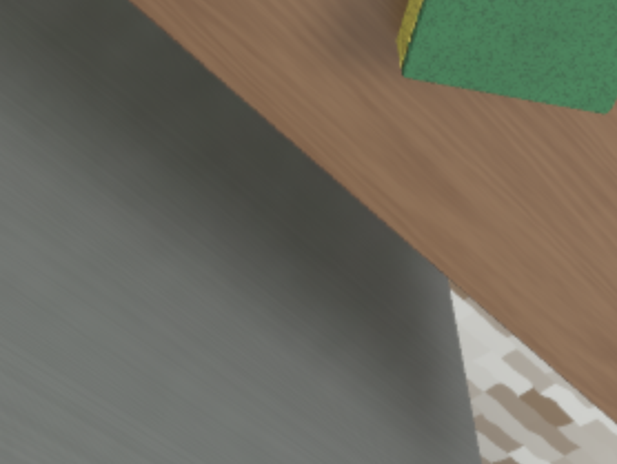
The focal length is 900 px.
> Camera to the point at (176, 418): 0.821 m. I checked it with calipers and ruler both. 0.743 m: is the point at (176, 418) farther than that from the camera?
yes
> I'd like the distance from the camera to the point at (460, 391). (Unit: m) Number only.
1.306
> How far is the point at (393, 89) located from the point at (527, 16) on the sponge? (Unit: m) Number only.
0.104
